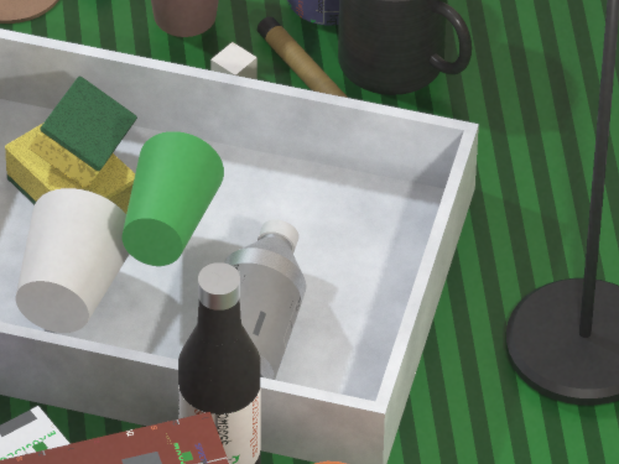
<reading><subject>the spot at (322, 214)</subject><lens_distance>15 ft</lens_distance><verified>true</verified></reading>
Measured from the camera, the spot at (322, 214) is 15 ft away.
